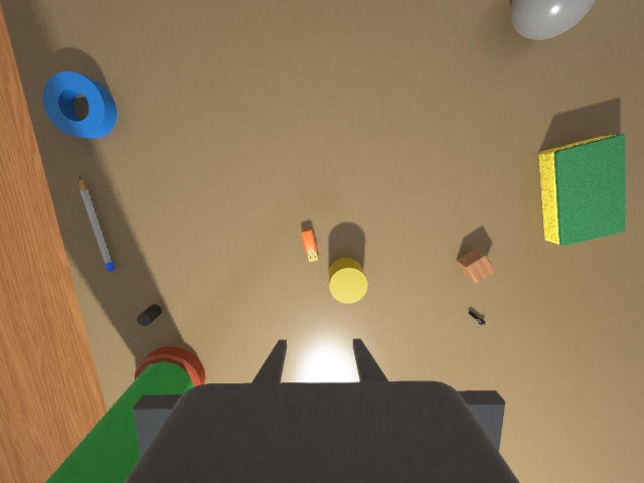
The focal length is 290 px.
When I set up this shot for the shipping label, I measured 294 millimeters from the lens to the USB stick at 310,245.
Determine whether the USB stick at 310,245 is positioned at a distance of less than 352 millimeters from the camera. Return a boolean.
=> True
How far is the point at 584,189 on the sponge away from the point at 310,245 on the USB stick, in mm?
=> About 259 millimeters.
